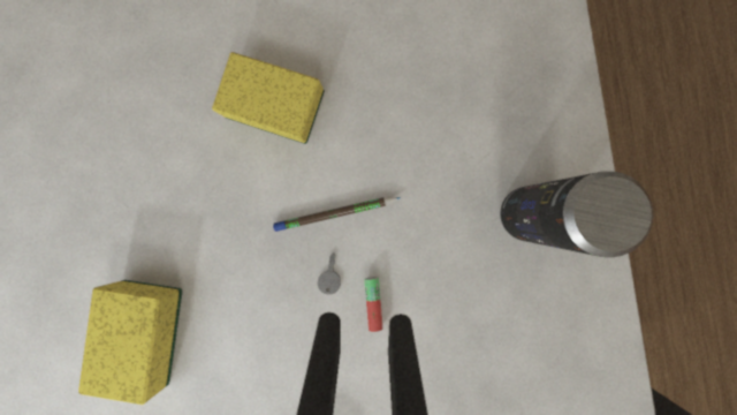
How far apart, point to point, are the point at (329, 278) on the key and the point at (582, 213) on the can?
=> around 22.6 centimeters
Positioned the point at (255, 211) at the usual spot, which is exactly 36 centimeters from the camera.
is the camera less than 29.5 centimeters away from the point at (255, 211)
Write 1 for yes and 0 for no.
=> 0
